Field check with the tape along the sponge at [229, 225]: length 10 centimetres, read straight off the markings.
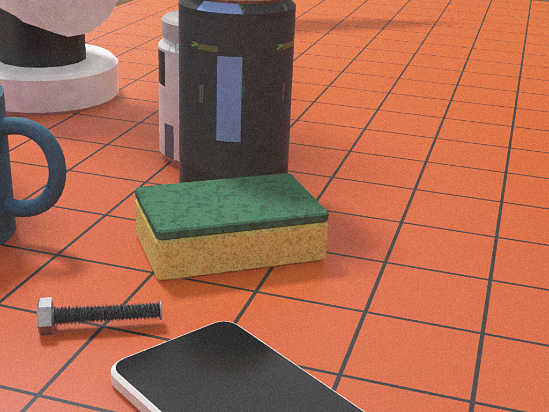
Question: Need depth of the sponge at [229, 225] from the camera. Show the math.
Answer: Actual size = 10.0 cm (your figure)
Endpoints: (137, 235), (328, 217)
Size in pixels = sqrt((328 - 137)^2 + (235 - 217)^2) = 192 px
Focal length: about 850 px
Distance from the camera = focal length * actual size / size in pixels = 850 * 10.0 / 192 = 44.3 cm
